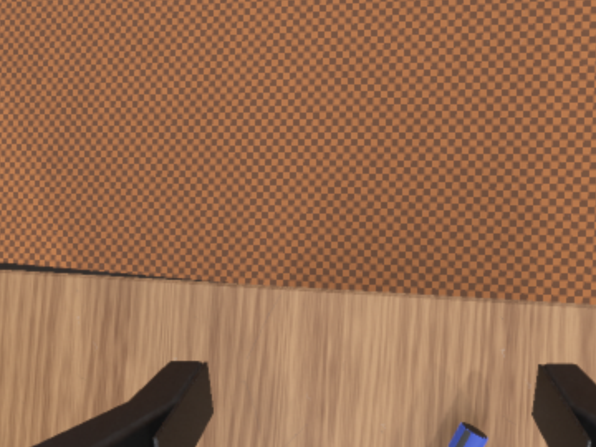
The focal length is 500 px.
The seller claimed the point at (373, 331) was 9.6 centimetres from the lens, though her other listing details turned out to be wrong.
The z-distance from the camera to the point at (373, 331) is 24.1 centimetres.
